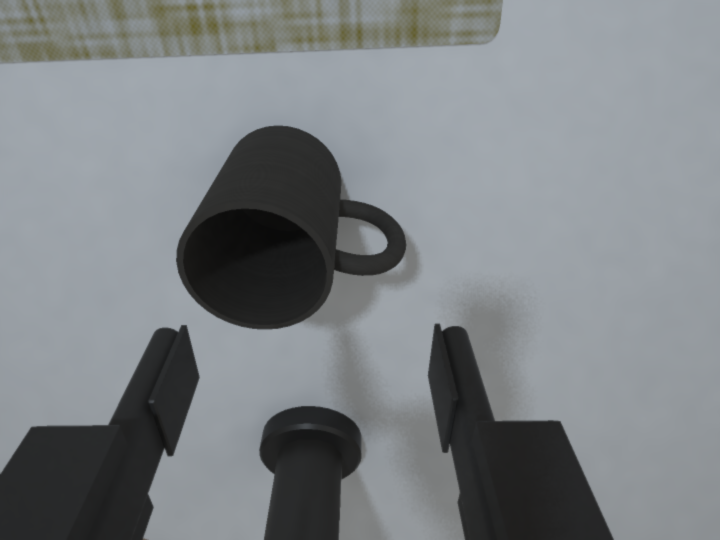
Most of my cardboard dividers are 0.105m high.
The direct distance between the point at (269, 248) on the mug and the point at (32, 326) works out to 0.212m.
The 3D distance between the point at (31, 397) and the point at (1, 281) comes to 0.126m.
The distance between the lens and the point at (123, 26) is 0.239m.
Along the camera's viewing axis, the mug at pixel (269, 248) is 0.285m out.
